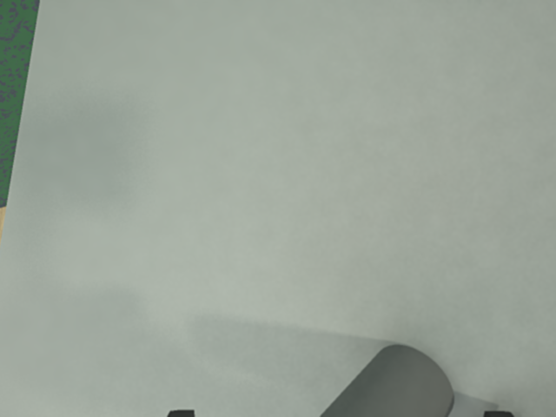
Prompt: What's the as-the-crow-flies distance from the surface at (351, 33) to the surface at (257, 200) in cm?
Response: 5.4 centimeters

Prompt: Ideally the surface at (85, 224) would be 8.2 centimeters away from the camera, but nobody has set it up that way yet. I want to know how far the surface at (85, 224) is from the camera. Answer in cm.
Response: 21.4 centimeters

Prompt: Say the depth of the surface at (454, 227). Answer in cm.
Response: 9.2 centimeters

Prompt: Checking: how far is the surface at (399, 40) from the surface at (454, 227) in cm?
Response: 3.9 centimeters

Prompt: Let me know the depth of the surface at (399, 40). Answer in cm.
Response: 8.8 centimeters

